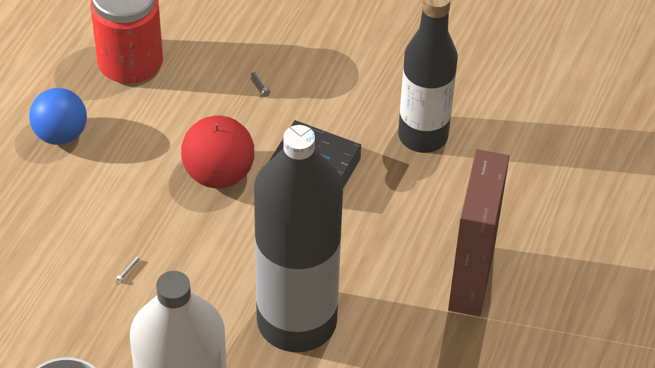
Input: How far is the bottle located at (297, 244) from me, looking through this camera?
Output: approximately 172 centimeters
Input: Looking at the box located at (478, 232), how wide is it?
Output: approximately 4 centimeters
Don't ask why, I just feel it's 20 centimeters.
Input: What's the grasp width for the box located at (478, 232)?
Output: approximately 4 centimeters
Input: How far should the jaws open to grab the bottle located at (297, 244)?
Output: approximately 9 centimeters
